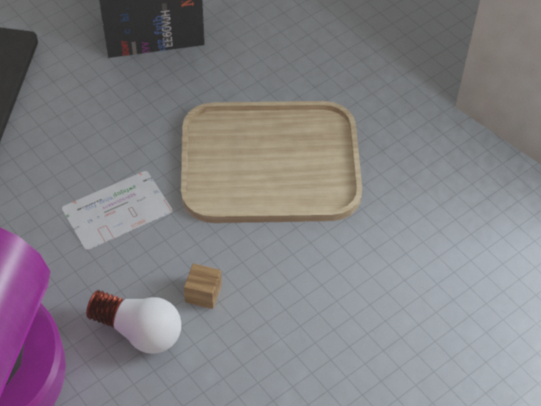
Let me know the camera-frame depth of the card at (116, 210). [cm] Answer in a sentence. The camera sees the card at (116, 210) at a depth of 98.3 centimeters.
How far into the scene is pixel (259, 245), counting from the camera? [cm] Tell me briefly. In camera coordinates, pixel (259, 245) has a depth of 96.4 centimeters.
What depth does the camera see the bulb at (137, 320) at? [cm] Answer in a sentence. The bulb at (137, 320) has a depth from the camera of 87 centimeters.
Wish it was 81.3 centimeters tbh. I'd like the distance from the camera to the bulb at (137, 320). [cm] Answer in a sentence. Measured from the camera, the bulb at (137, 320) is 87 centimeters away.
